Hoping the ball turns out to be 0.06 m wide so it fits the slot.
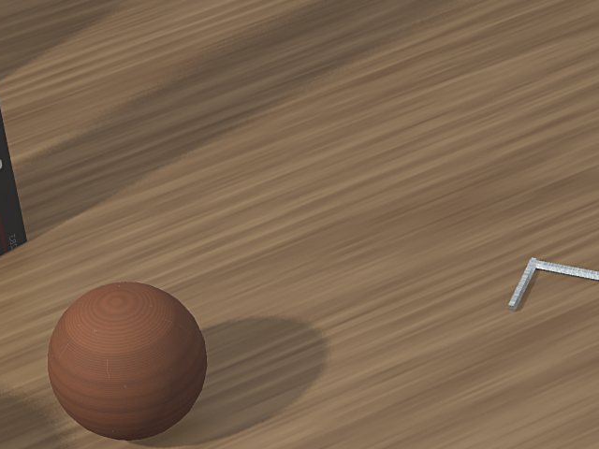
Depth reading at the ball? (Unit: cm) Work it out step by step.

True size ≈ 5.6 cm
Edges: (71, 305), (183, 417)
Size in pixels = √((183 - 71)² + (417 - 305)²) = 158 px
Focal length ≈ 2370 px
Depth = focal length × true size / size in pixels = 2370 × 5.6 / 158 = 84.0 cm
